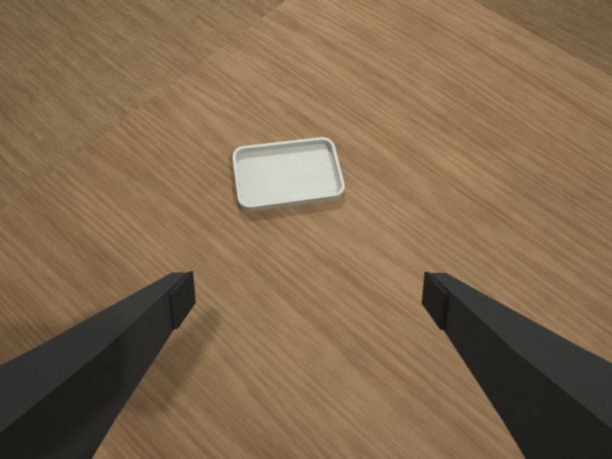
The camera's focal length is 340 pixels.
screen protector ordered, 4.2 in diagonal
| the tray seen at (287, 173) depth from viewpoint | 17.8 in |
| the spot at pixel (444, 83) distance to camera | 21.1 in |
